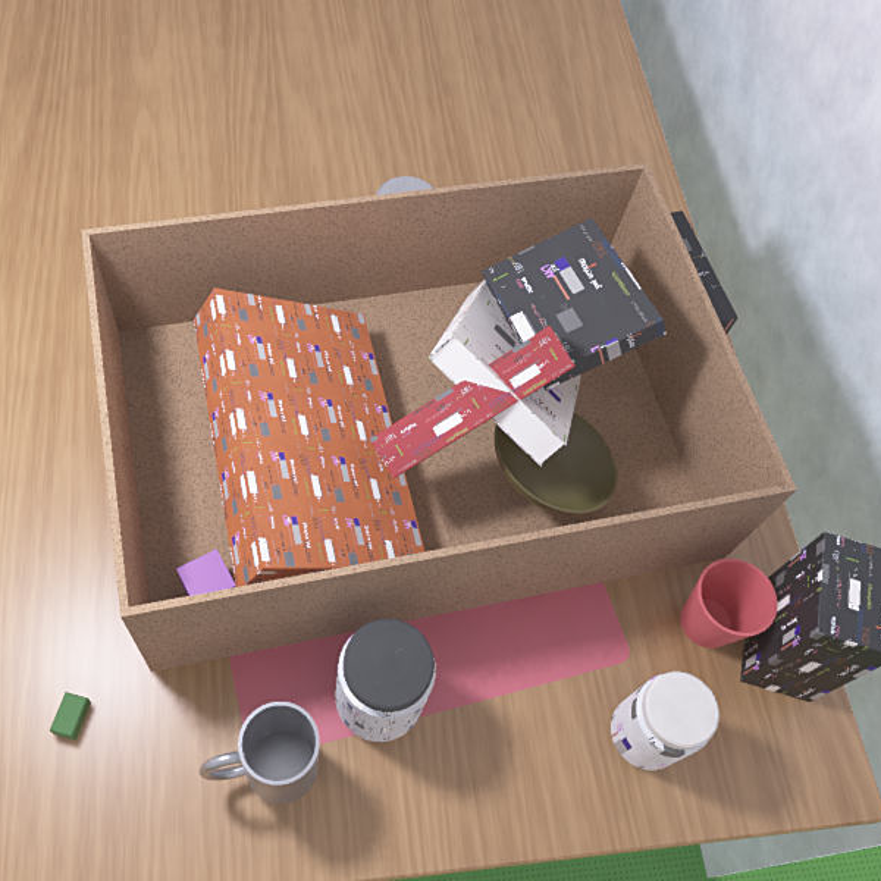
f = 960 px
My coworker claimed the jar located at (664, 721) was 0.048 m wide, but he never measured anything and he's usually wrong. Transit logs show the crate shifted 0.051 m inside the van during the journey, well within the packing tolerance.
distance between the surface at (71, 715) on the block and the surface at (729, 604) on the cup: 0.648 m
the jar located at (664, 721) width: 0.068 m
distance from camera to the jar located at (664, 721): 0.824 m
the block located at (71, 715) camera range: 0.87 m
